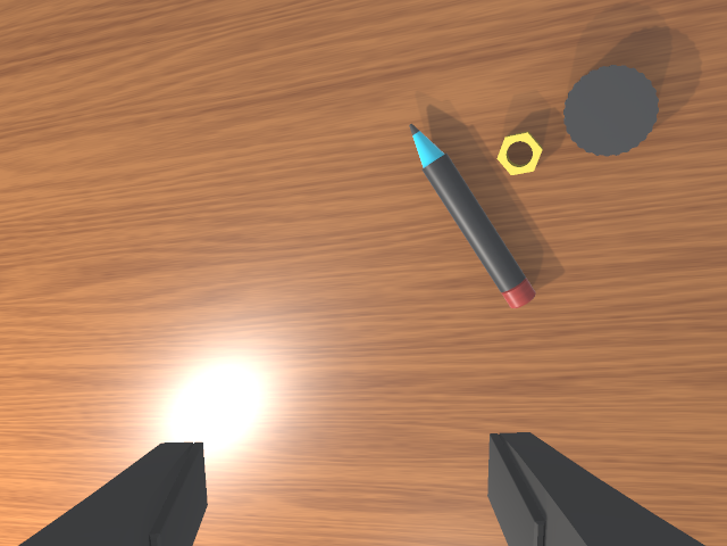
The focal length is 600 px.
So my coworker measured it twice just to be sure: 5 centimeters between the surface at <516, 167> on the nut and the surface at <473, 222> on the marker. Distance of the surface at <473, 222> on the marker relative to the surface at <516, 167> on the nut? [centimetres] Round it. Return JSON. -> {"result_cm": 5}
